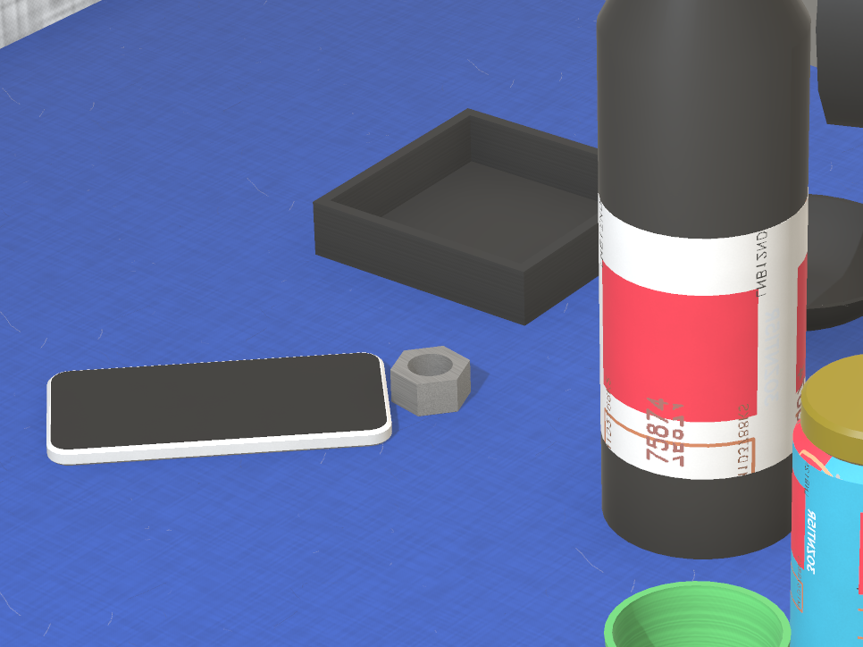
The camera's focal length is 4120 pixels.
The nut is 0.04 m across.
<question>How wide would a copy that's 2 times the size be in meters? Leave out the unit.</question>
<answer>0.08</answer>
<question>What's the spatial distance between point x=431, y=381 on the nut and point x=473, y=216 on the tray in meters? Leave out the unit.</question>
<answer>0.21</answer>
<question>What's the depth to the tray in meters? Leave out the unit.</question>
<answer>2.23</answer>
